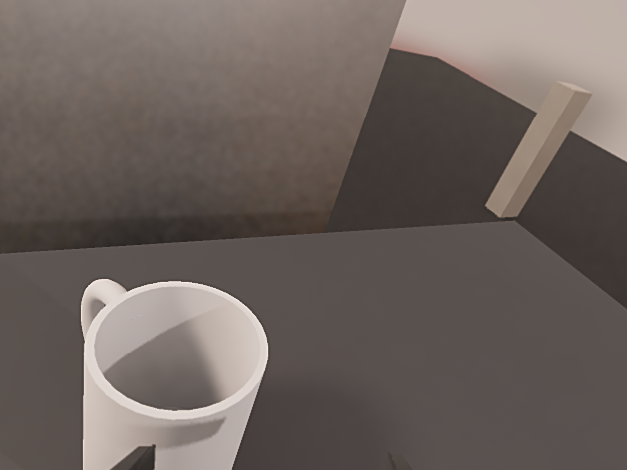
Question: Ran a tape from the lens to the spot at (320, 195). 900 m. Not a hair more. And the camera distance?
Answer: 900 m can't be right. It looks like about 900 millimetres.

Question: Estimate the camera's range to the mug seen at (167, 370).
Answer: 225 millimetres

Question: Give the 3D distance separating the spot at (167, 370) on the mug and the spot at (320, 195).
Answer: 694 millimetres

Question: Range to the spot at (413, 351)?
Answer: 332 millimetres

